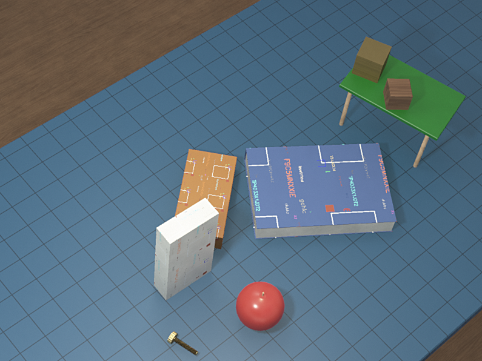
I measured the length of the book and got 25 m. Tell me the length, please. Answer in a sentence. Roughly 25 cm. The 25 m figure must have the wrong number or unit.
